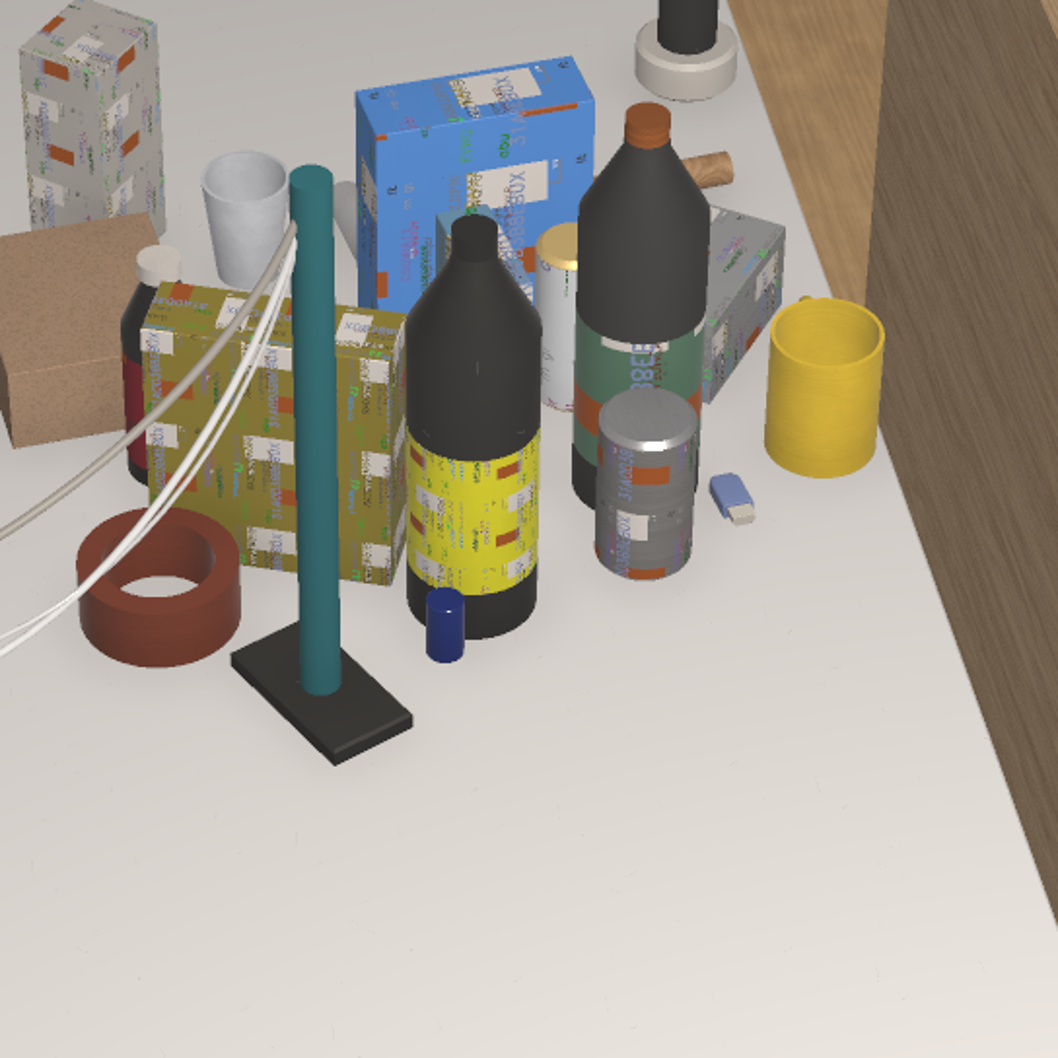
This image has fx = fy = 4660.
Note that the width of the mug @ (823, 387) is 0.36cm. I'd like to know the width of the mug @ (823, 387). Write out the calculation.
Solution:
0.36cm can't be right, so I'll go by the picture.
Depth ~ 320.7 cm
Endpoints: (766, 383), (879, 391)
Size in pixels = sqrt((879 - 766)**2 + (391 - 383)**2) = 113 px
True size = depth * size in pixels / focal length = 320.7 * 113 / 4660 = 7.8 cm
